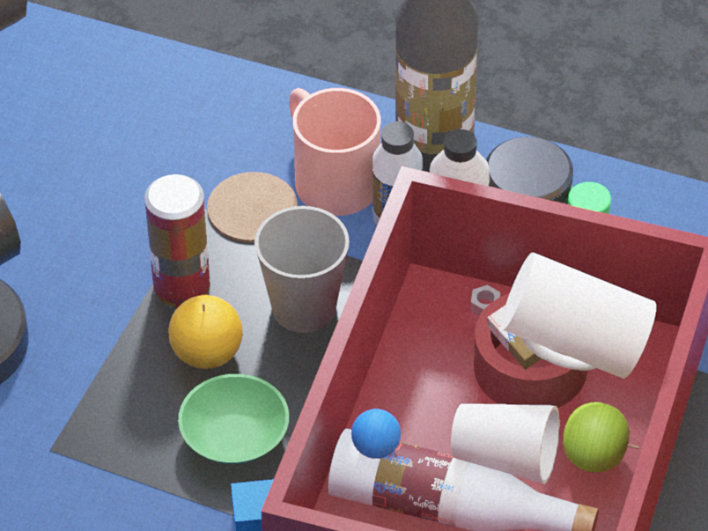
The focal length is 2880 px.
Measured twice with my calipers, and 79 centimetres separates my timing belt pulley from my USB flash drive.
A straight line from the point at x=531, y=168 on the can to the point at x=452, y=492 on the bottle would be 40 centimetres long.
